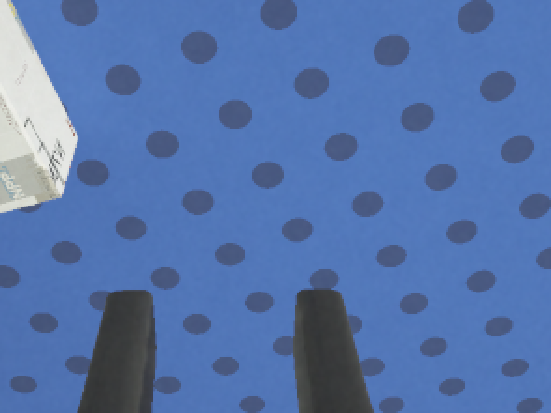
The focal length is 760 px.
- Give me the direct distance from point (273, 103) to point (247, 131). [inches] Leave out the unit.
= 0.5
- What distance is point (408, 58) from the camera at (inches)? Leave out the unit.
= 8.9
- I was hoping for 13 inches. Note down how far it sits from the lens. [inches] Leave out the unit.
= 8.9
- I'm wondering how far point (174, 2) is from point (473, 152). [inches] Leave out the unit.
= 4.2
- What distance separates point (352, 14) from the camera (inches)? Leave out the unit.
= 8.5
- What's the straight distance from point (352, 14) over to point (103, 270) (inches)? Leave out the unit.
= 4.9
